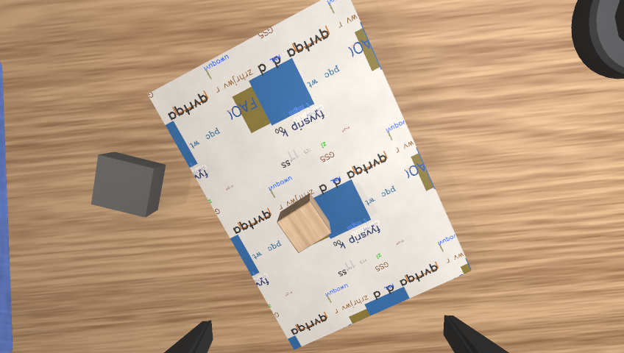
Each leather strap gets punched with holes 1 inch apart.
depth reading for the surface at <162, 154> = 11 inches
